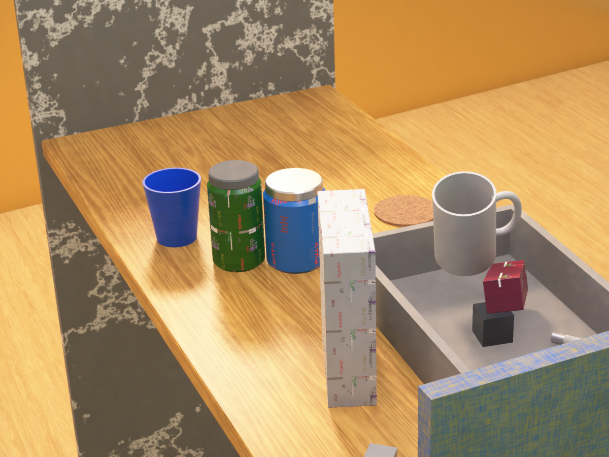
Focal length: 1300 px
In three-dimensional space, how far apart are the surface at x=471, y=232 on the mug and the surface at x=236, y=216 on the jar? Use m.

0.34 meters

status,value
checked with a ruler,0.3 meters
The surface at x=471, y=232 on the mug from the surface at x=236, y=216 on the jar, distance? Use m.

0.3 meters

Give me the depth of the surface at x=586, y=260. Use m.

3.14 meters

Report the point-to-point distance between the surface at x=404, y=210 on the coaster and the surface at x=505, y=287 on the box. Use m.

0.4 meters

